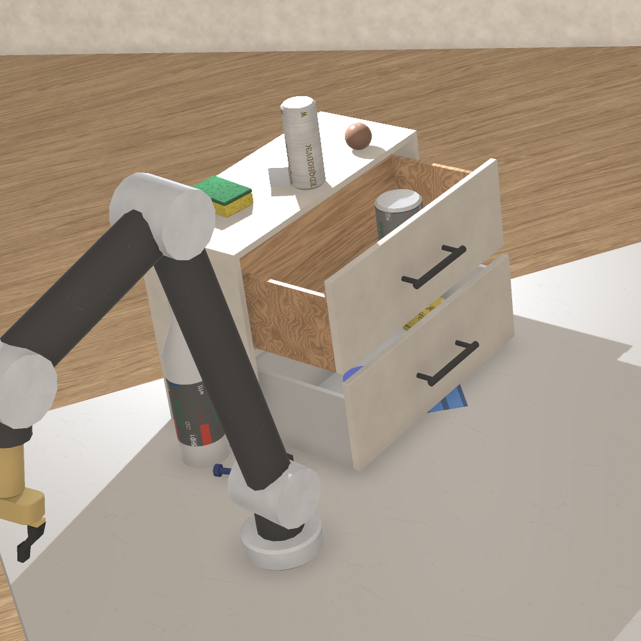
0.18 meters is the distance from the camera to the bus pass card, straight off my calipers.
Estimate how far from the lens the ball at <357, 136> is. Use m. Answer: 2.69 m.
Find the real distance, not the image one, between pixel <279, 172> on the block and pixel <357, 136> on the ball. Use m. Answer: 0.15 m.
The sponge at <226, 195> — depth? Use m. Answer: 2.57 m.
